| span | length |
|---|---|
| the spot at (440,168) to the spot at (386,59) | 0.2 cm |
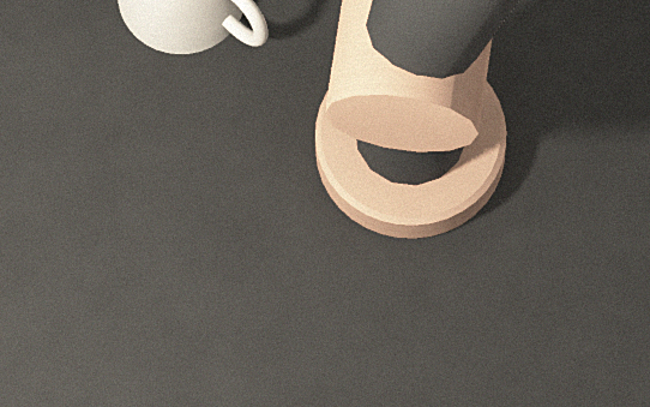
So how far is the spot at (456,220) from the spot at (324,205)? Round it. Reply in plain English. ~0.1 meters
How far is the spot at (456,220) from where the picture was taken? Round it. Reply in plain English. Close to 3 meters.
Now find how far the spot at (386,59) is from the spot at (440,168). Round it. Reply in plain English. 0.2 cm can't be right. It looks like about 0.2 meters.
